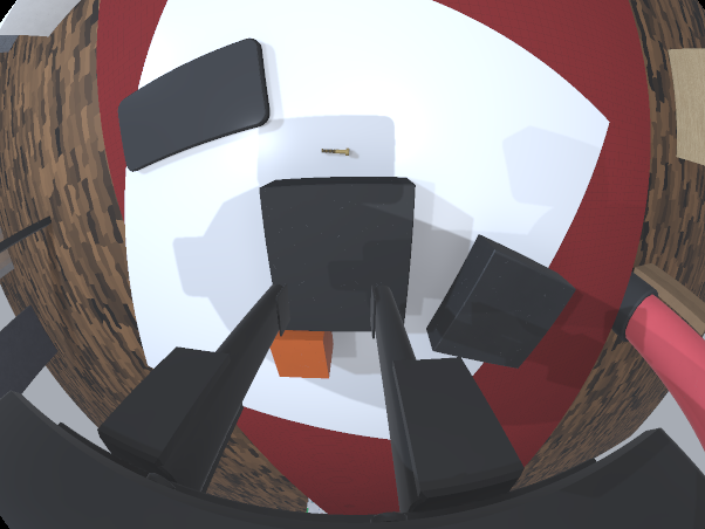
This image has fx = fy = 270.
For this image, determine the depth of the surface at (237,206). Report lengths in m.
The camera sees the surface at (237,206) at a depth of 0.198m.
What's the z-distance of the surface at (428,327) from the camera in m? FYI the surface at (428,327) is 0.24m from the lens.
In camera coordinates, the surface at (428,327) has a depth of 0.24m.
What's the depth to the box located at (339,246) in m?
The box located at (339,246) has a depth from the camera of 0.172m.
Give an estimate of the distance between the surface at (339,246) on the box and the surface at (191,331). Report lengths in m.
A string stretched from the surface at (339,246) on the box to the surface at (191,331) would measure 0.213m.
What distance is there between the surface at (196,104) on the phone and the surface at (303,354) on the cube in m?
A straight line from the surface at (196,104) on the phone to the surface at (303,354) on the cube would be 0.213m long.
